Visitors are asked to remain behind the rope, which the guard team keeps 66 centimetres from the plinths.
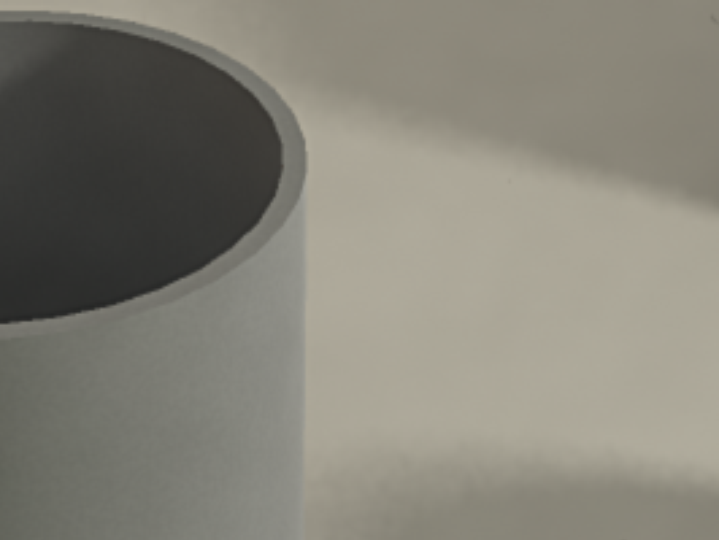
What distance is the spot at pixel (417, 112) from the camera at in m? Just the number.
0.553
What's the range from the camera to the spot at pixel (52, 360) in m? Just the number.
0.309
